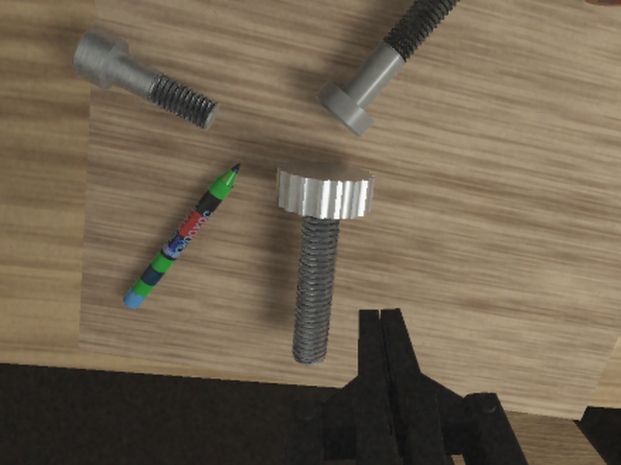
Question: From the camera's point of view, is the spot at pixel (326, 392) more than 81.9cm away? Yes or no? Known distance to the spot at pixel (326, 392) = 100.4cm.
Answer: yes

